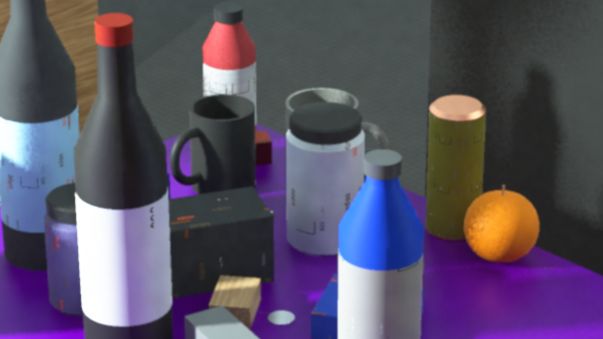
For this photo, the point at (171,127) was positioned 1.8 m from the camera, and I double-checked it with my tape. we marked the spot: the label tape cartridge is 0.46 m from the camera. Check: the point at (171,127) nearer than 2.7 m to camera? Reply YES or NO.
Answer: YES
